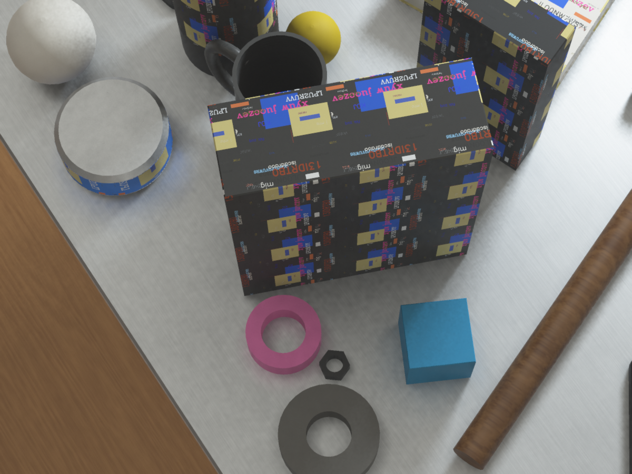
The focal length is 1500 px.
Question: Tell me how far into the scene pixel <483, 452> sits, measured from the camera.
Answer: about 103.3 cm

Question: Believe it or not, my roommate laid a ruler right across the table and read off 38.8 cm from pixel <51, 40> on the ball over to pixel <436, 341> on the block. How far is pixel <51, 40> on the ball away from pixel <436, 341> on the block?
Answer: 38.8 cm

